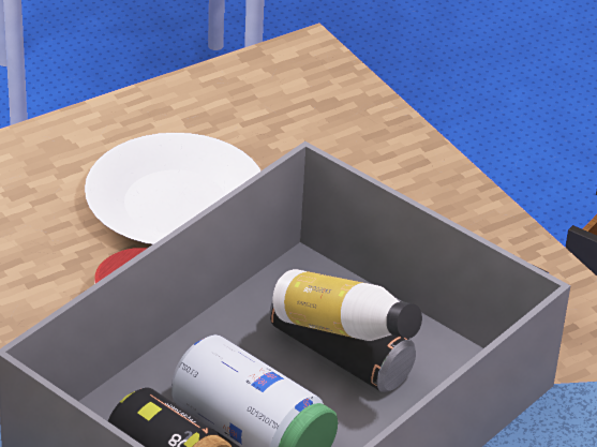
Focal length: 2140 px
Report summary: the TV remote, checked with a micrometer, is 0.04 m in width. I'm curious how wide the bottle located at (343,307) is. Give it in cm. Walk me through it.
Depth ≈ 184.4 cm
Edges: (342, 334), (353, 281)
Size in the image = √((353 − 342)² + (334 − 281)²) = 54 px
Real size = depth × size in the image ÷ focal length = 184.4 × 54 ÷ 2140 = 4.7 cm
